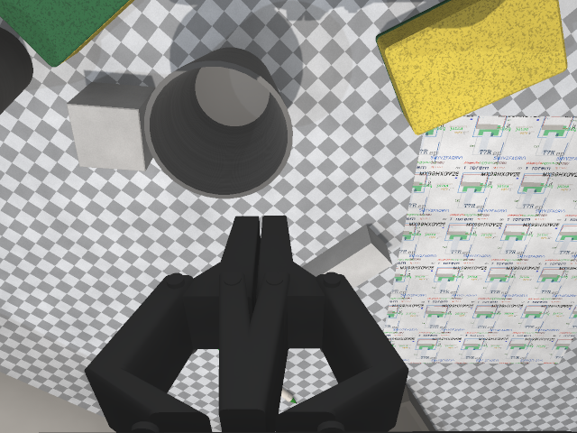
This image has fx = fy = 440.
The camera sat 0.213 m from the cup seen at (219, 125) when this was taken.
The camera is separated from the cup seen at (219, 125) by 0.213 m.
